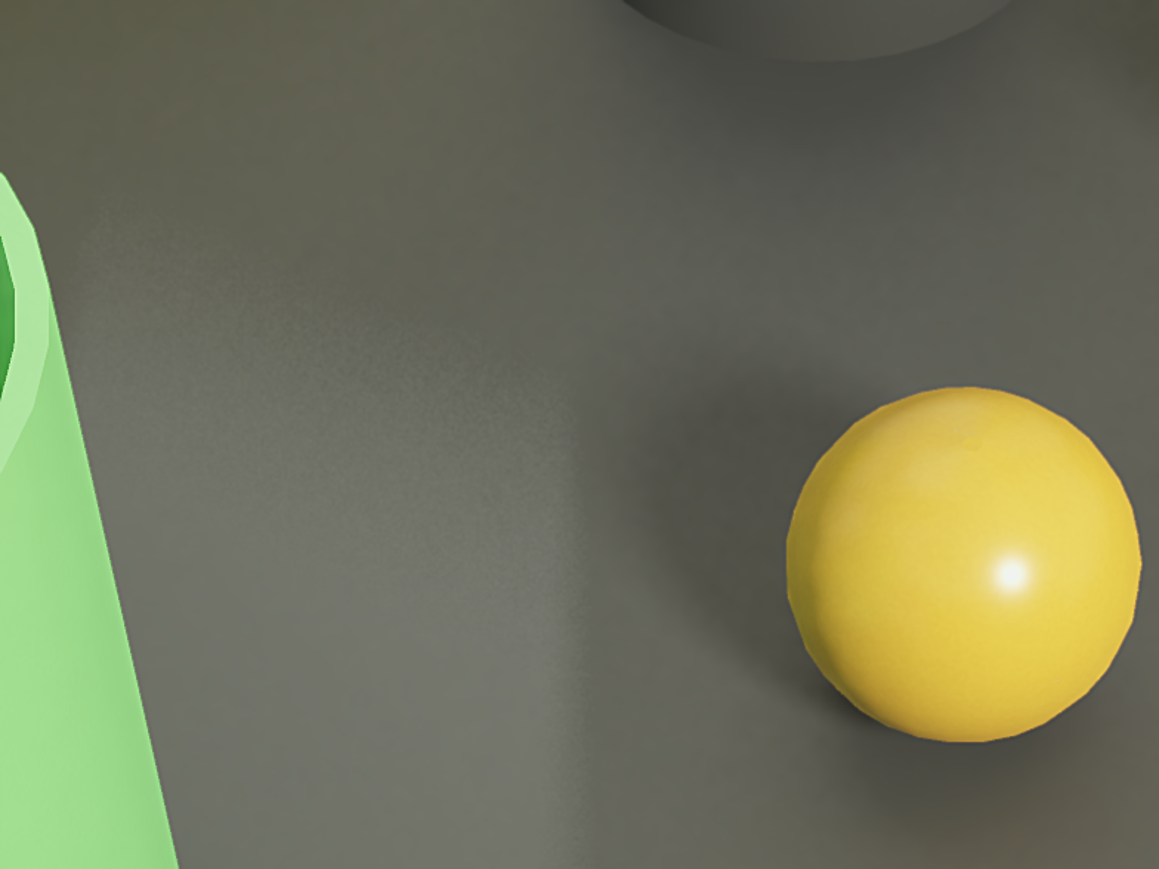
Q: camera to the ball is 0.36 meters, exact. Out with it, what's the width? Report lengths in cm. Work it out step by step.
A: Depth ≈ 36.0 cm (from the question)
Edges: (787, 564), (1140, 564)
Span in pixels = 1140 - 787 = 353 px
Focal length ≈ 3330 px
Actual span = depth * span in pixels / focal length = 36.0 * 353 / 3330 = 3.8 cm
